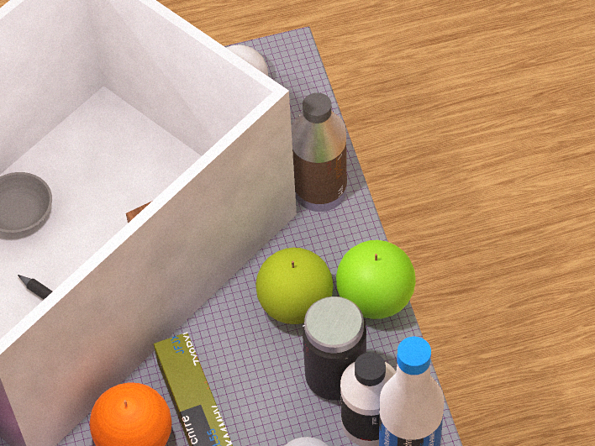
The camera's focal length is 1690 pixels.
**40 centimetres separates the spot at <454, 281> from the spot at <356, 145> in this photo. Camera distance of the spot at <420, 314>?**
342 centimetres.

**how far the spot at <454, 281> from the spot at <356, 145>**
You said it's 40 centimetres.

